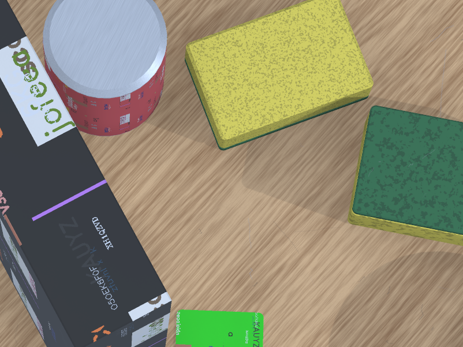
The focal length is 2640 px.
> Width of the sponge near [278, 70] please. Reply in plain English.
Looks like 0.07 metres.
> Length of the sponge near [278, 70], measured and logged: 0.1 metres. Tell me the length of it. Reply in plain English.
That's given as 0.1 metres.
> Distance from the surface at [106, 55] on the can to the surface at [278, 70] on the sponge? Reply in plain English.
I get 0.13 metres.
